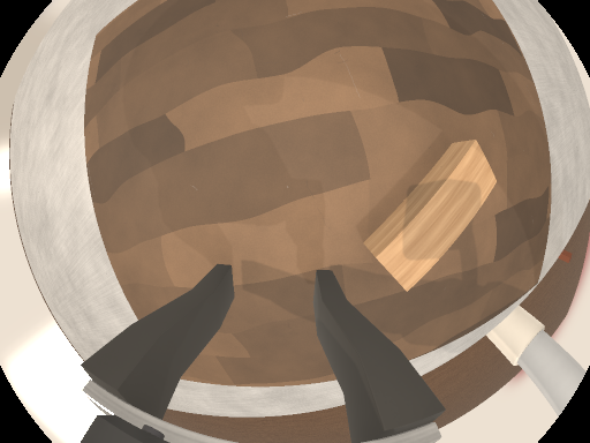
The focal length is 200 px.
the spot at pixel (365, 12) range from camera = 7.9 centimeters
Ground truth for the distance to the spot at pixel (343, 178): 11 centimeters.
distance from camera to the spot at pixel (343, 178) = 11 centimeters
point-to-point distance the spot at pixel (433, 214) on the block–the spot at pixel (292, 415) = 208.8 centimeters
